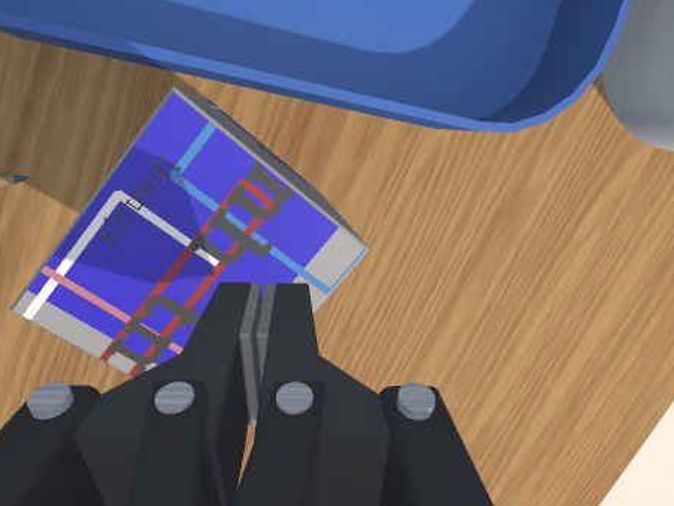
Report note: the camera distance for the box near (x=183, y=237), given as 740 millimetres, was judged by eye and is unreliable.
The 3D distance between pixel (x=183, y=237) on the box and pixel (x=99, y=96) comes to 102 millimetres.
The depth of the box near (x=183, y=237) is 97 millimetres.
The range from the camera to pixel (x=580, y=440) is 262 millimetres.
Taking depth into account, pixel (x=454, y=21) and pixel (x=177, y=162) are 137 millimetres apart.
